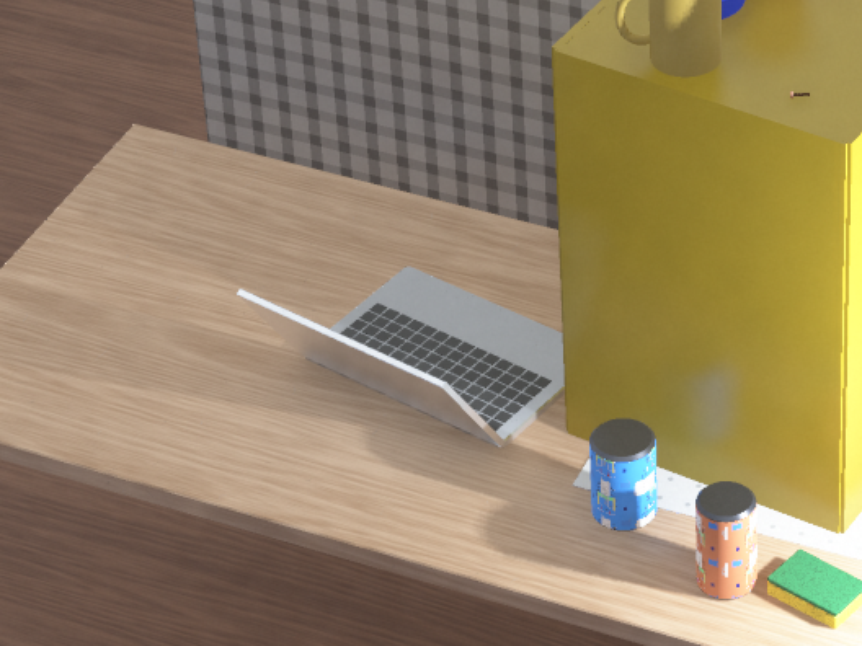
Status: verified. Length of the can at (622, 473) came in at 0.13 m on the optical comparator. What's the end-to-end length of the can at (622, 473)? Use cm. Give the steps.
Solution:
Real size = 13.0 cm (given)
Answer: 13.0 cm
